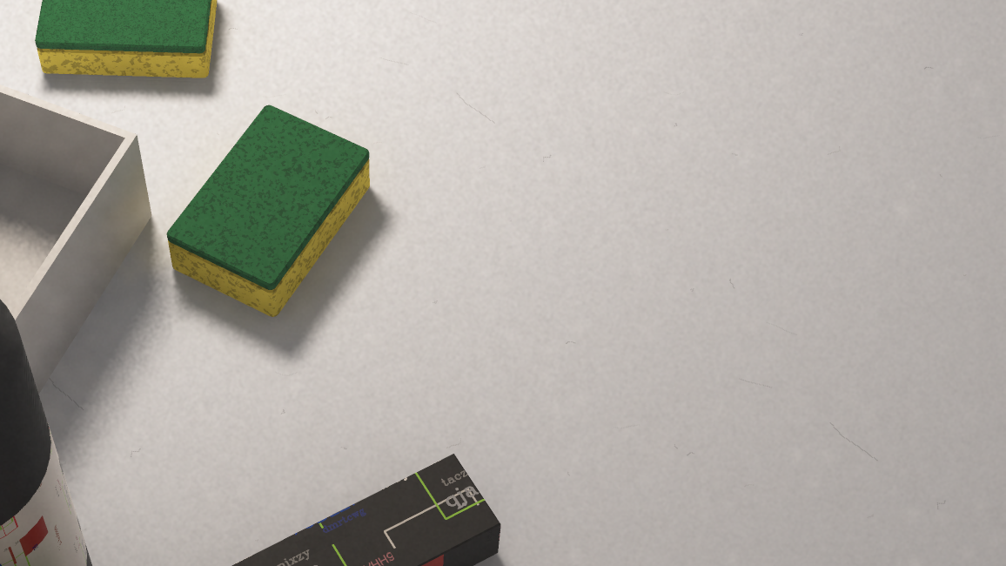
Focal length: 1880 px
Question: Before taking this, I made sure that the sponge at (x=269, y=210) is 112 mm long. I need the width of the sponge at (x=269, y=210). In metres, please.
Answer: 0.075 metres

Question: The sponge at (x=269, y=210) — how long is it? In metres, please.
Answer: 0.112 metres

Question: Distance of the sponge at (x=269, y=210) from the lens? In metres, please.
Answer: 1.04 metres

